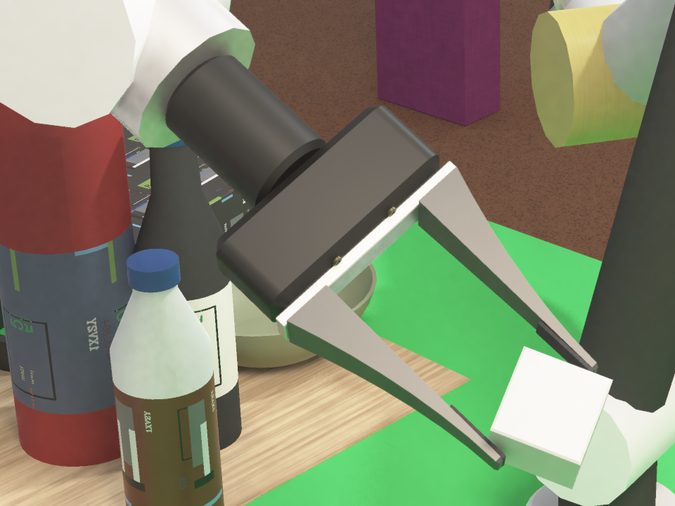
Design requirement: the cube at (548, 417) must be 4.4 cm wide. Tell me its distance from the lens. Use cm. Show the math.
True span ≈ 4.1 cm
Edges: (502, 400), (592, 434)
Span in the image = √((592 − 502)² + (434 − 400)²) = 96 px
Focal length ≈ 1910 px
Distance from the camera = focal length × true span / span in the image = 1910 × 4.1 / 96 = 81.6 cm
